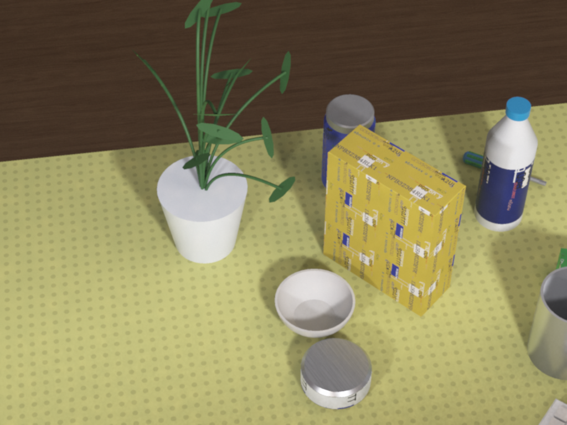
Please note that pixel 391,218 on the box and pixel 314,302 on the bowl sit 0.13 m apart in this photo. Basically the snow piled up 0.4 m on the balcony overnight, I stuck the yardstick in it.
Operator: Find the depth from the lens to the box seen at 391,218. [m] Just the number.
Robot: 1.23
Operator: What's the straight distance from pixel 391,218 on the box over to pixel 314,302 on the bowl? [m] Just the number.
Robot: 0.13
